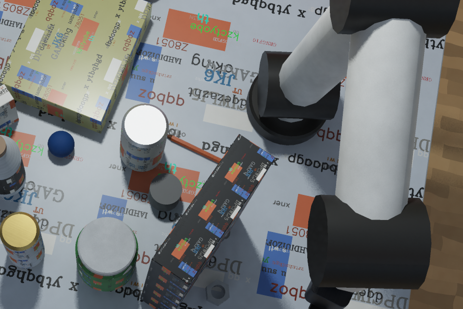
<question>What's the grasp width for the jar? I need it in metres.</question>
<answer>About 0.08 m.</answer>
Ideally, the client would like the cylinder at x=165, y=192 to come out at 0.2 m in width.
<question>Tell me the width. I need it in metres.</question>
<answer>About 0.05 m.</answer>
